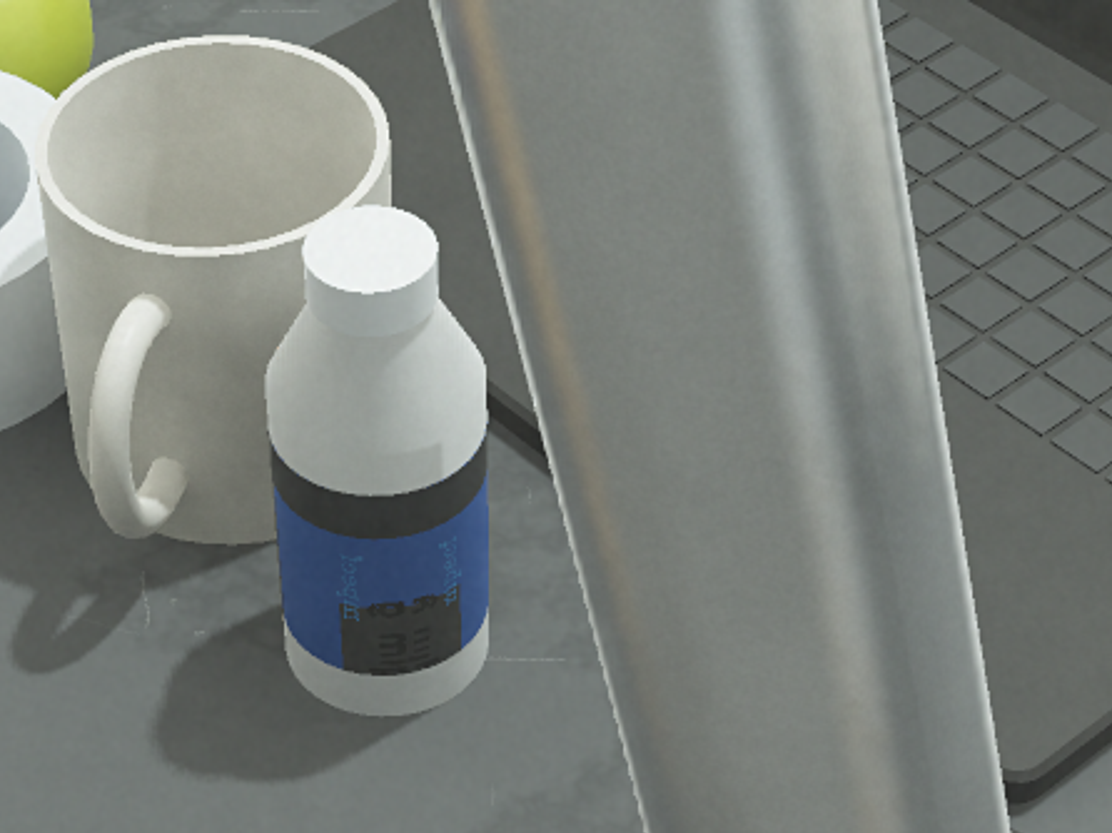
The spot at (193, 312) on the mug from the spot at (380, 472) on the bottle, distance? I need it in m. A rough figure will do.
Close to 0.08 m.
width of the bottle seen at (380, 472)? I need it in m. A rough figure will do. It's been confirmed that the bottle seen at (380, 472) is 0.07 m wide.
0.07 m, going by the figure you gave.
